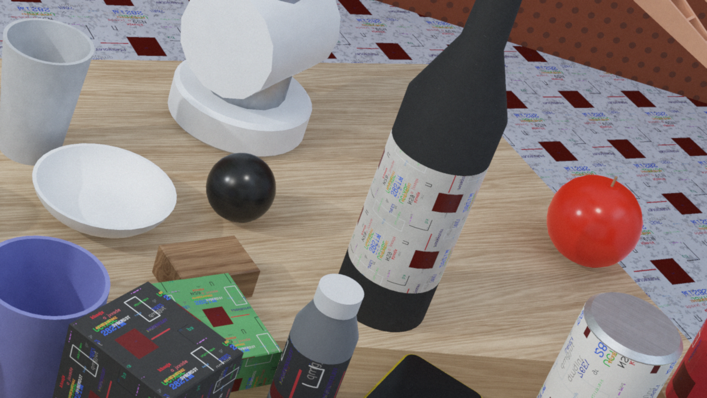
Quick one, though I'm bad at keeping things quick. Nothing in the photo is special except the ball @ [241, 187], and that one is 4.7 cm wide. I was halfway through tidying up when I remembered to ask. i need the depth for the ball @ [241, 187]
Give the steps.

Physical span: about 4.7 cm (as stated)
Opposite edges: (206, 187), (275, 187)
Span in pixels = 275 - 206 = 69 px
Focal length: about 1250 px
Depth = focal length * physical span / span in pixels = 1250 * 4.7 / 69 = 85.1 cm
